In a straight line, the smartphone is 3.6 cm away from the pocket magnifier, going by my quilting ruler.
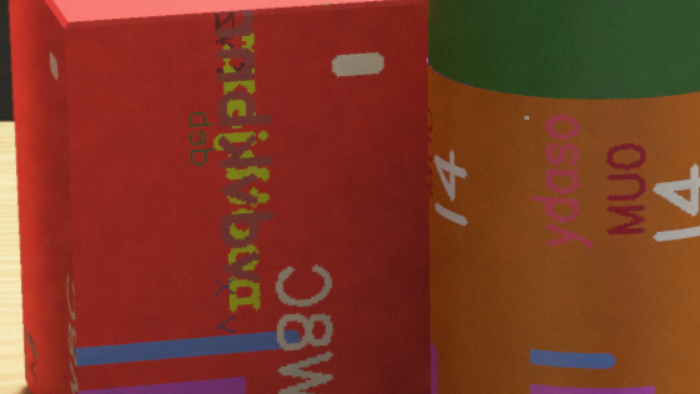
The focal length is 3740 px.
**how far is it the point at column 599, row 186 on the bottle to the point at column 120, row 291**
8.6 cm

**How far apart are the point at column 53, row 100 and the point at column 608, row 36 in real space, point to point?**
10.1 cm

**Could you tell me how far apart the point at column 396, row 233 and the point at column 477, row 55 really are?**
5.8 cm

